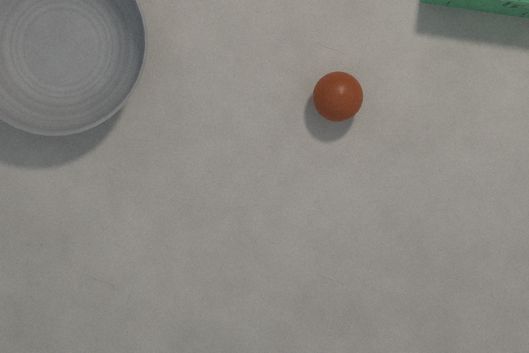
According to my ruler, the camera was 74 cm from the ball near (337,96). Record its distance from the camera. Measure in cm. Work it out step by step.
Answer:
Distance = 74.0 cm (your figure)
There's nothing to calculate: the depth is 74.0 cm.
